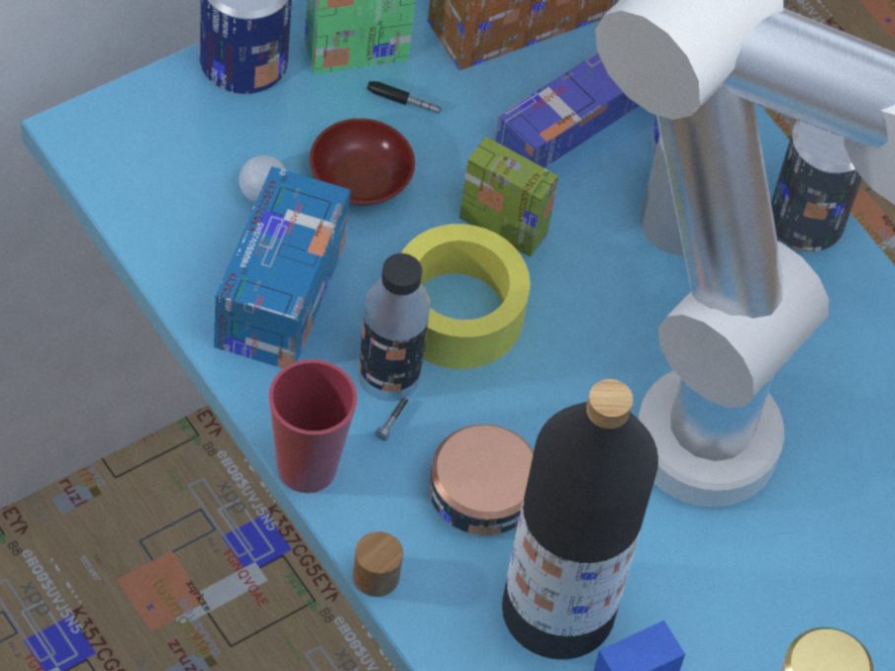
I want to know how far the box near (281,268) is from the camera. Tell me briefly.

2.33 m or so.

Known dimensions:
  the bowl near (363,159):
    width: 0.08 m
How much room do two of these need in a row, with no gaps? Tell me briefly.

It works out to 0.16 m.

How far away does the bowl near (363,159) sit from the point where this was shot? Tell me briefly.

2.4 m from the camera.

